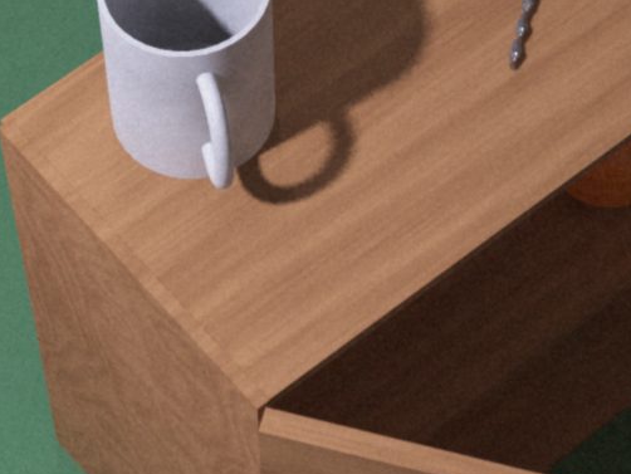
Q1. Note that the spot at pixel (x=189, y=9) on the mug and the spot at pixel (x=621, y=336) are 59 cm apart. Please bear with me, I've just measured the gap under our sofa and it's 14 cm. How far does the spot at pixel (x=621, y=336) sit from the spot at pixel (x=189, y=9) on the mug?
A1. 59 cm.

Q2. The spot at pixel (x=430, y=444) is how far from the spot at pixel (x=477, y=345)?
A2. 23 cm.

